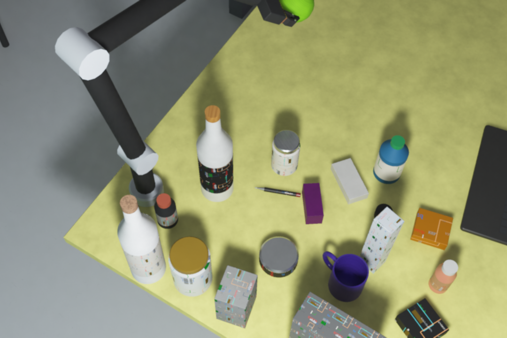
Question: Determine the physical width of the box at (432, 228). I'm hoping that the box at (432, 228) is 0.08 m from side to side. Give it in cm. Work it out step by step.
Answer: Depth ≈ 148.1 cm
Edge pixels: (414, 223), (449, 234)
Apparent size = √((449 − 414)² + (234 − 223)²) = 37 px
Focal length ≈ 670 px
Real size = depth × apparent size ÷ focal length = 148.1 × 37 ÷ 670 = 8.2 cm
